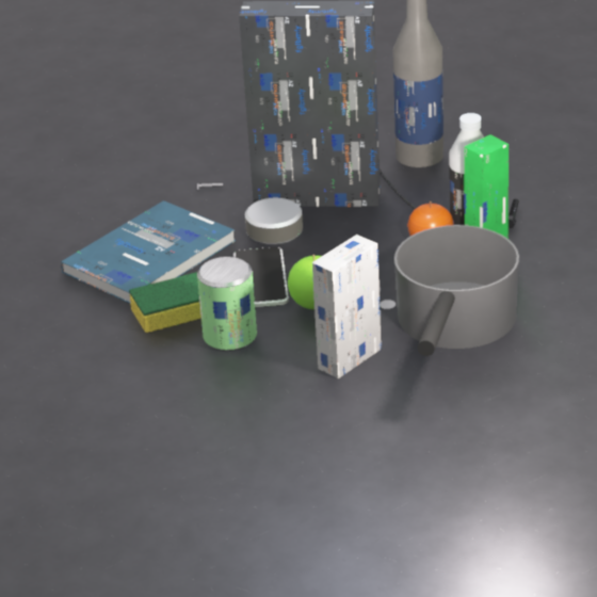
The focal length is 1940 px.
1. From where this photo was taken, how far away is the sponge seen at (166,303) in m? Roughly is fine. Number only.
2.7
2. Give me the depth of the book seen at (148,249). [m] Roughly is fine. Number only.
2.9
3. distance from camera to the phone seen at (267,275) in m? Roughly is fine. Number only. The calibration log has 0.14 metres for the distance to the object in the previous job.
2.8
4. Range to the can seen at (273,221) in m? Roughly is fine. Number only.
2.9
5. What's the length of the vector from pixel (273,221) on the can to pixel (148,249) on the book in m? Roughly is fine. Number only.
0.2
